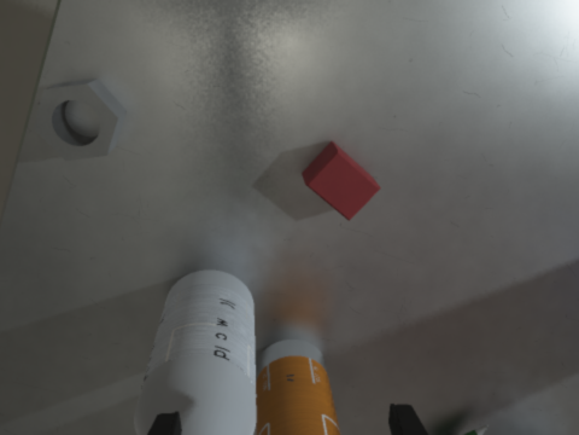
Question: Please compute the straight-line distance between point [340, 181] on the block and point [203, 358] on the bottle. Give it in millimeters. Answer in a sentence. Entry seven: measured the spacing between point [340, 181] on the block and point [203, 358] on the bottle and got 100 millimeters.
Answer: I get 100 millimeters.

